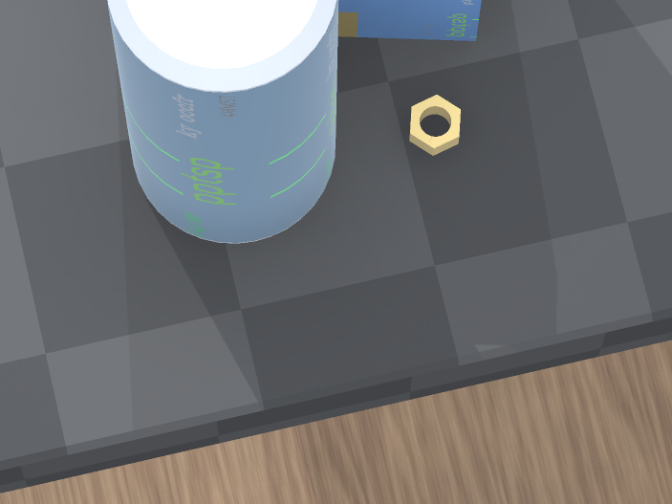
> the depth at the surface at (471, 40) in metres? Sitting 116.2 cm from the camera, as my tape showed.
1.162 meters
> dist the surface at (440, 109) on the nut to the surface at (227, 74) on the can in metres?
0.172 meters
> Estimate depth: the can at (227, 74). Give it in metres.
0.991 meters
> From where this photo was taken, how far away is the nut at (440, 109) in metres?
1.151 meters
